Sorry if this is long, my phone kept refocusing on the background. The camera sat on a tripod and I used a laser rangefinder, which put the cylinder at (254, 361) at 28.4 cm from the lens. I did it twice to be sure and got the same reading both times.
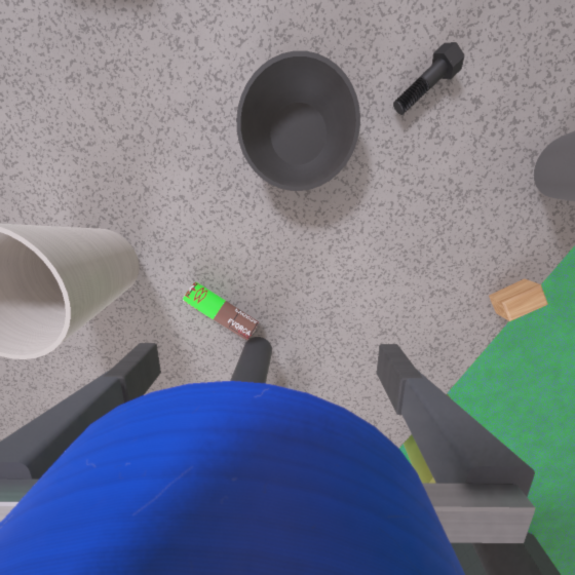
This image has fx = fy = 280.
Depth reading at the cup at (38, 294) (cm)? The cup at (38, 294) sits 27.2 cm from the camera.
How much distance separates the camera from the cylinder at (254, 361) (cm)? The cylinder at (254, 361) sits 28.4 cm from the camera.
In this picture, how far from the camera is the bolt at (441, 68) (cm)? The distance from the camera to the bolt at (441, 68) is 23 cm.
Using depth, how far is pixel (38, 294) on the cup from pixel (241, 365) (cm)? The direct distance between pixel (38, 294) on the cup and pixel (241, 365) works out to 21.1 cm.
